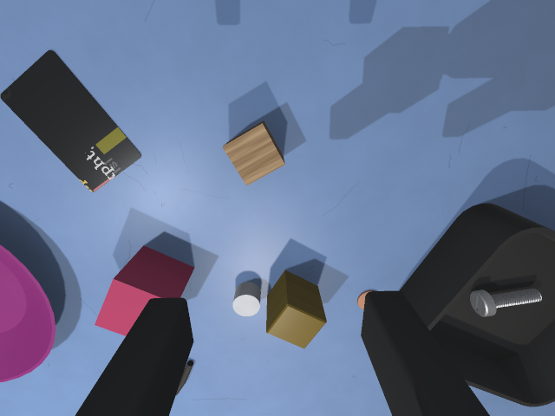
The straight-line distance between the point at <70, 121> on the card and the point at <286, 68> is 0.161 metres.
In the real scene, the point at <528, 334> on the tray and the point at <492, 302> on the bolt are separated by 0.096 metres, point to point.
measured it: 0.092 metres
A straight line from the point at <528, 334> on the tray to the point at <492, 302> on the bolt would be 0.092 metres long.
